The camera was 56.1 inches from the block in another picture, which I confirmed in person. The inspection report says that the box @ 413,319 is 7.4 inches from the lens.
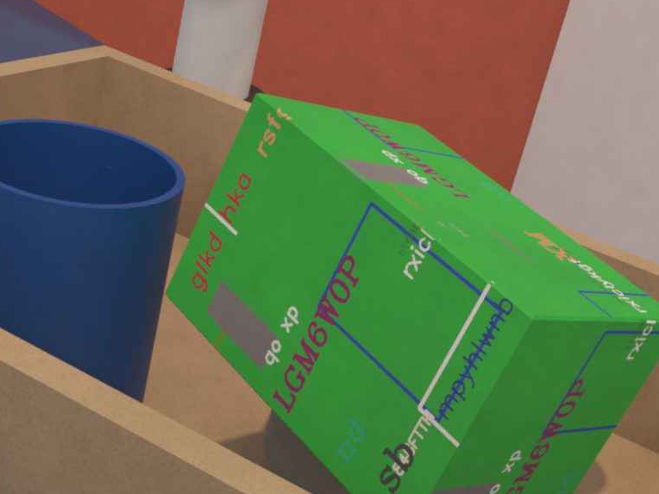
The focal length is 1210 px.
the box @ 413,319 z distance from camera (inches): 7.4
